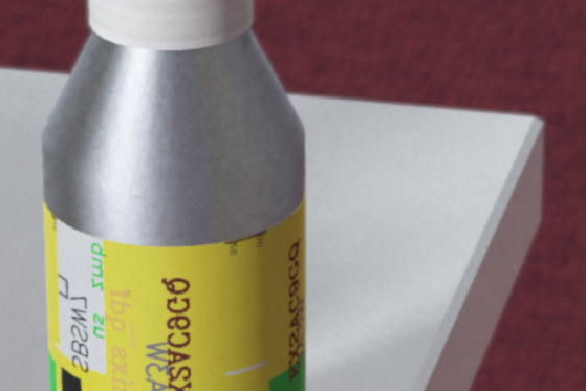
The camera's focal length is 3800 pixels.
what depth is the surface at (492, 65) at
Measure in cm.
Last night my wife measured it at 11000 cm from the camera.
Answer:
It looks closer to 292.9 cm, so I'd double-check that 11000 cm.
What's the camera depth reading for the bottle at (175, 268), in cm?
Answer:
68.8 cm
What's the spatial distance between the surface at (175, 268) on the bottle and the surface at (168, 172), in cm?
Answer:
1.9 cm
